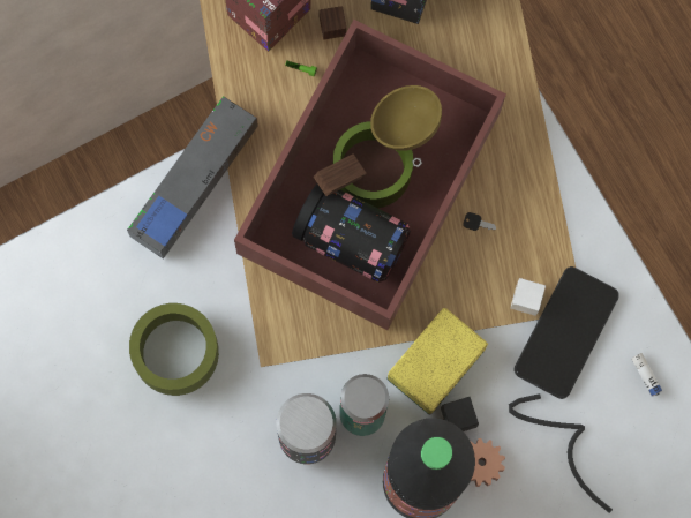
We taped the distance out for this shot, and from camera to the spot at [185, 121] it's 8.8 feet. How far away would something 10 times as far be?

88 feet

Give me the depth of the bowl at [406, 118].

Roughly 6.2 feet

